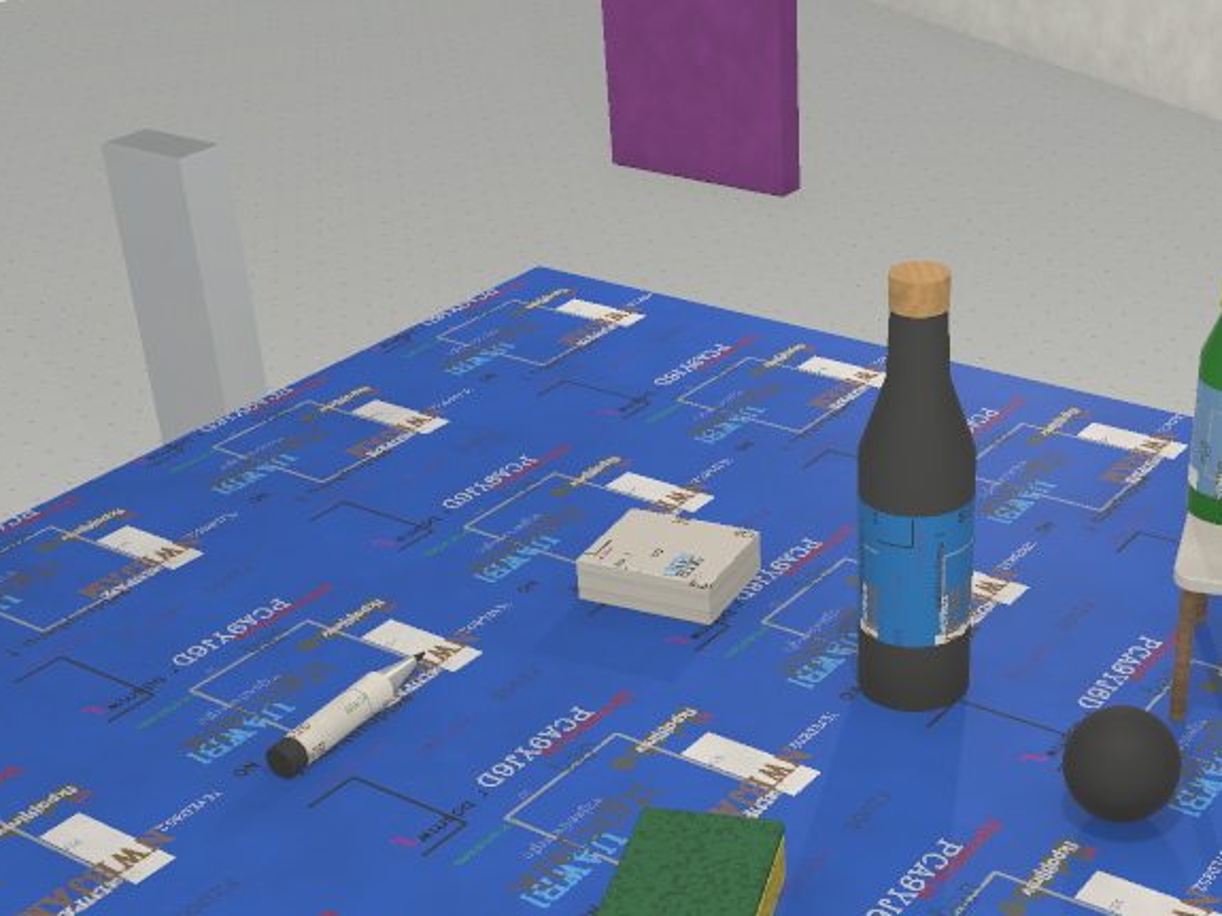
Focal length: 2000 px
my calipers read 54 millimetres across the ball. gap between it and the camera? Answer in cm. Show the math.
Physical size = 5.4 cm (from the question)
Endpoints: (1063, 764), (1180, 764)
Size in the image = 1180 − 1063 = 117 px
Depth = focal length × physical size ÷ size in the image = 2000 × 5.4 ÷ 117 = 92.3 cm
